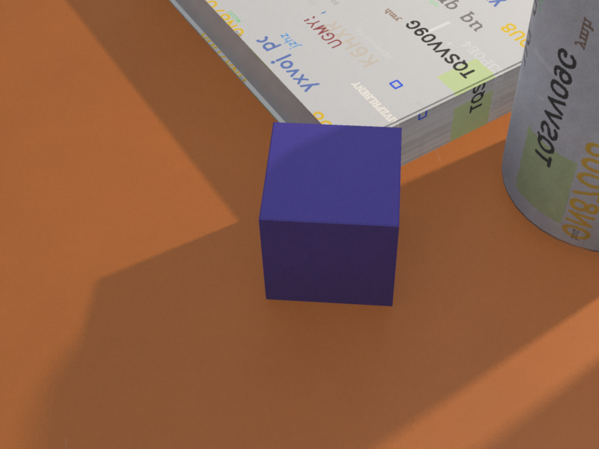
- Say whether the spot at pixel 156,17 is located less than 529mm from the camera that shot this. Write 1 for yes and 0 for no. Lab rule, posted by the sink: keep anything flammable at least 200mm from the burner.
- 1
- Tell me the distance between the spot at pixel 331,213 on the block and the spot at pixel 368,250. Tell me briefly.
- Looks like 18mm.
